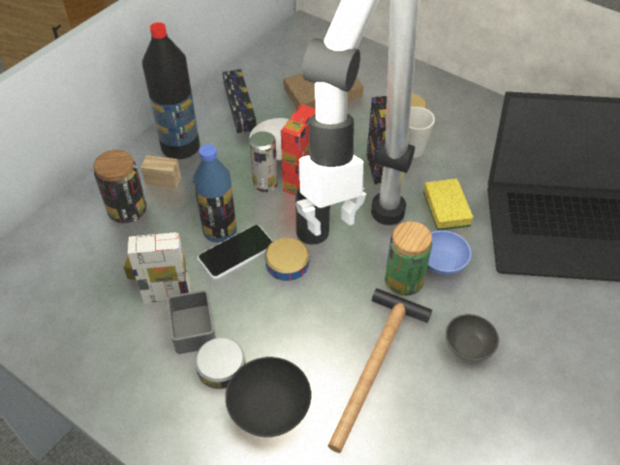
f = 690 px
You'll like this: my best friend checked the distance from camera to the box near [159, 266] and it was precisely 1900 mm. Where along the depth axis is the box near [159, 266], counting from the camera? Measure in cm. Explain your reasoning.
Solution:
Distance from the camera ≈ 190.0 cm, as given
So the depth is 190.0 cm.
